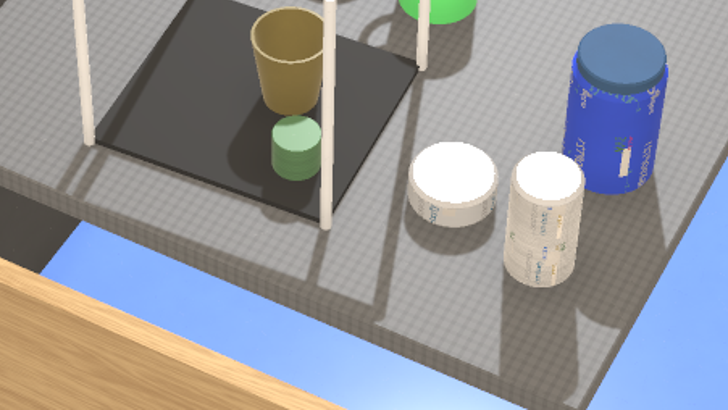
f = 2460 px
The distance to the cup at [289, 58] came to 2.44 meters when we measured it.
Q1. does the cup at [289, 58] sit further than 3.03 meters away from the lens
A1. no

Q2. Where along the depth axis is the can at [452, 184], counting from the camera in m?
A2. The camera is 2.32 meters from the can at [452, 184].

